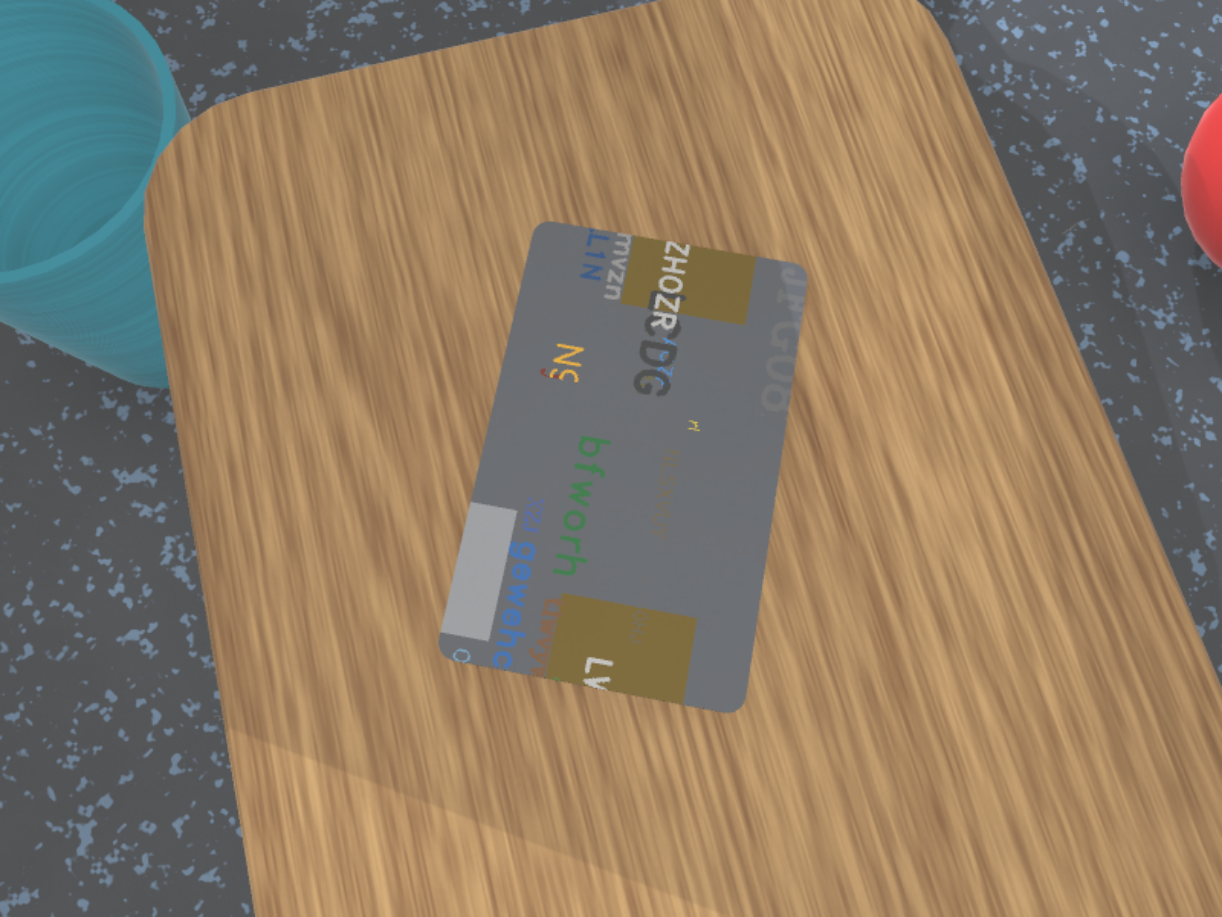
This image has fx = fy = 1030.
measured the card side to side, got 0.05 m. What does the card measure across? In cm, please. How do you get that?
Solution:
True span ≈ 5.0 cm (as stated)
Answer: 5.0 cm
